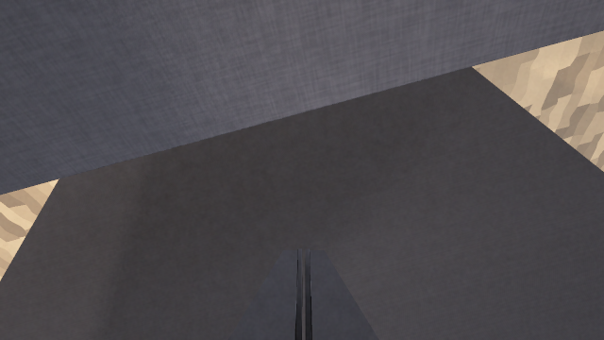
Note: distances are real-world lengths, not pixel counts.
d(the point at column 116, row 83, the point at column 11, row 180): 157 millimeters
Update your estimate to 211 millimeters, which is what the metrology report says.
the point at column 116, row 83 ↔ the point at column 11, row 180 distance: 211 millimeters
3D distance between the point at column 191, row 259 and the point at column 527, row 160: 910 millimeters
